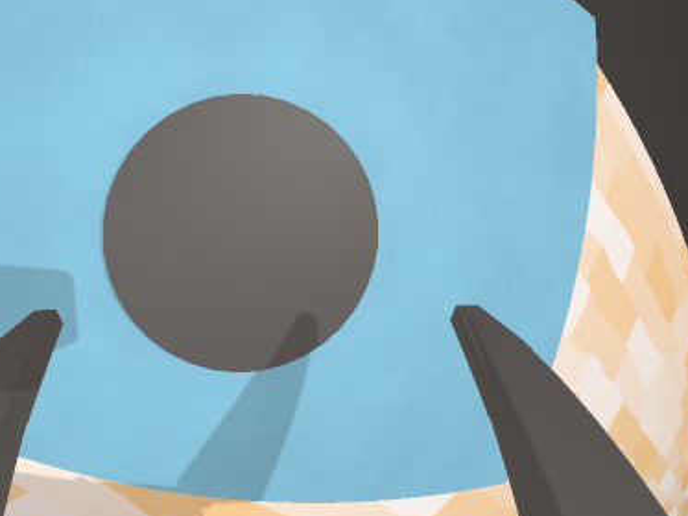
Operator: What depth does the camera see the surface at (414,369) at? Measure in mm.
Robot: 188 mm
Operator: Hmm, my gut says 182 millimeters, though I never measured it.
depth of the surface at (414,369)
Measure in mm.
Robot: 188 mm
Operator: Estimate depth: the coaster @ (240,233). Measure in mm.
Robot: 145 mm
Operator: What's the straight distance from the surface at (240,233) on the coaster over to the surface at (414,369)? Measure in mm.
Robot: 101 mm
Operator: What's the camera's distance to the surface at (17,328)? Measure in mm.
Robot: 79 mm
